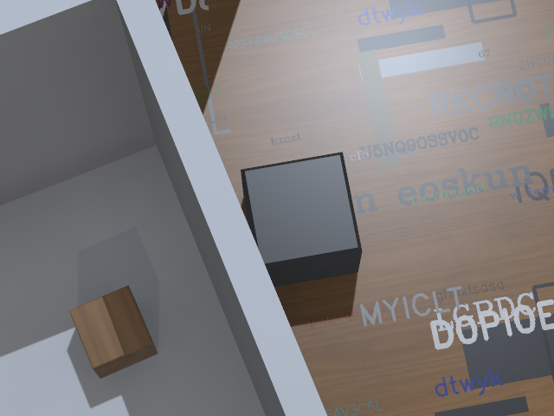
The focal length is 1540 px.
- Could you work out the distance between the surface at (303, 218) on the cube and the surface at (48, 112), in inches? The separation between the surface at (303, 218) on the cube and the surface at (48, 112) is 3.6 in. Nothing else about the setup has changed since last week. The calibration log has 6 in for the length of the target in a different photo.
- 3.6 in.
